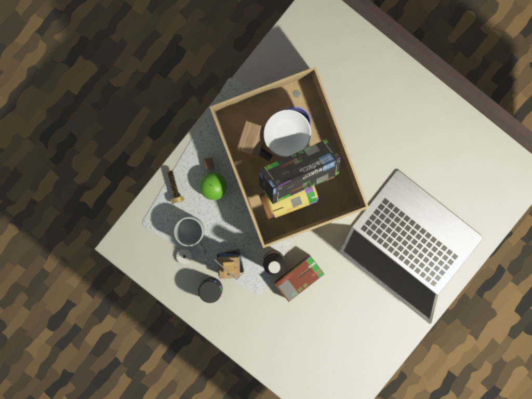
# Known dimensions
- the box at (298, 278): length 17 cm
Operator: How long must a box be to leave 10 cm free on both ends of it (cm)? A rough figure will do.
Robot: That comes to 37 cm.
